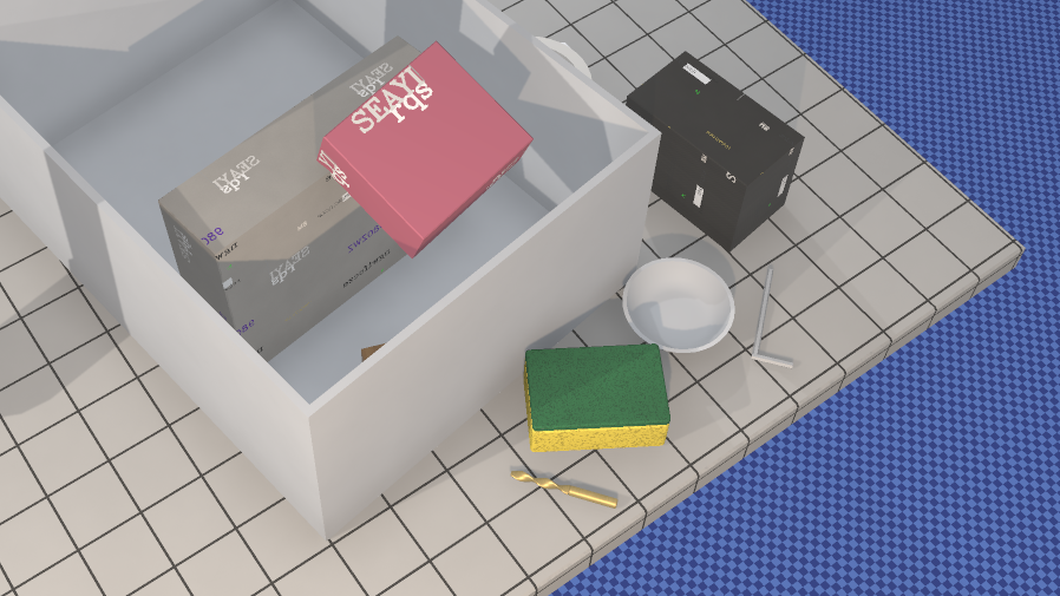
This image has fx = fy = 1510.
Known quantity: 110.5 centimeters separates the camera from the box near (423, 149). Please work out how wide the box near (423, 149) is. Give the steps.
Depth ≈ 110.5 cm (given)
Endpoints: (360, 205), (484, 90)
Apparent size = √((484 − 360)² + (205 − 90)²) = 169 px
Actual size = depth × apparent size / focal length = 110.5 × 169 / 1510 = 12.4 cm
